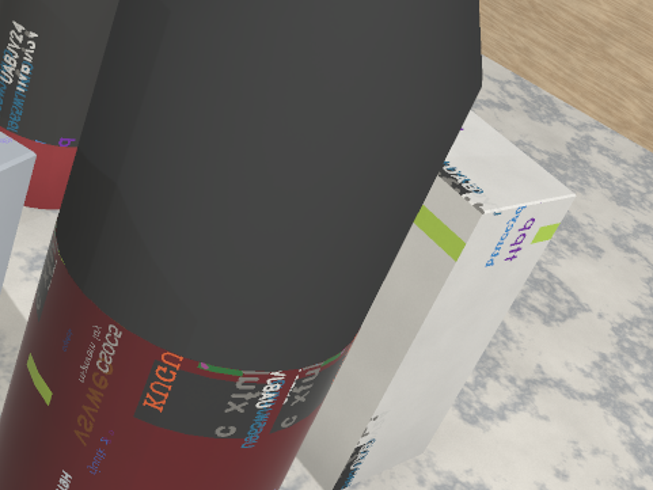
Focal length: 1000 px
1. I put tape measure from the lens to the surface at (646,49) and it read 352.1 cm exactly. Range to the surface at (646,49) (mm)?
3521 millimeters
